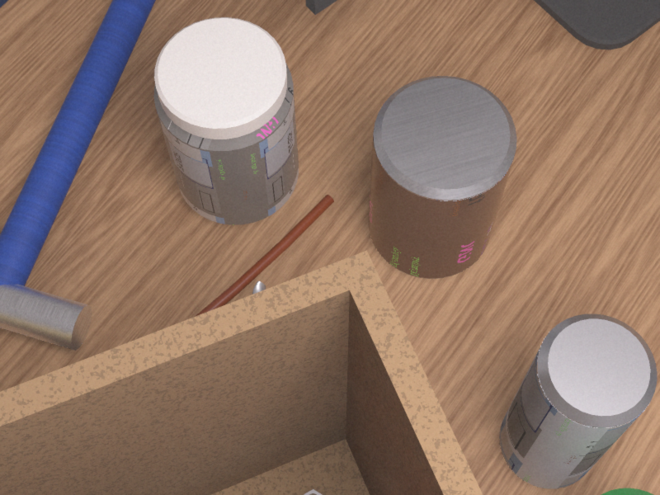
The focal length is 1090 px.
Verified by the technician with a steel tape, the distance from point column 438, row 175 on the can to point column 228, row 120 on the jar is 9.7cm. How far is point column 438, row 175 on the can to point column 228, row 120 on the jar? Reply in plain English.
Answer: The stated value is 9.7cm.
